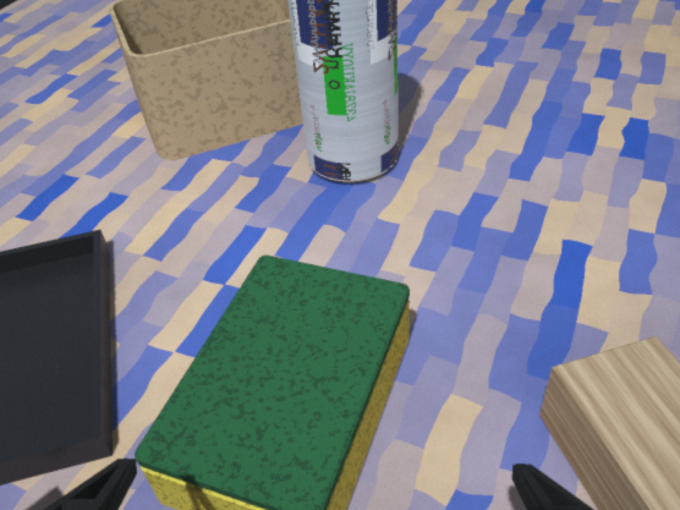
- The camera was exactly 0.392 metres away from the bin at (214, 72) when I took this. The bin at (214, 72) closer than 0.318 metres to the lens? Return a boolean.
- False
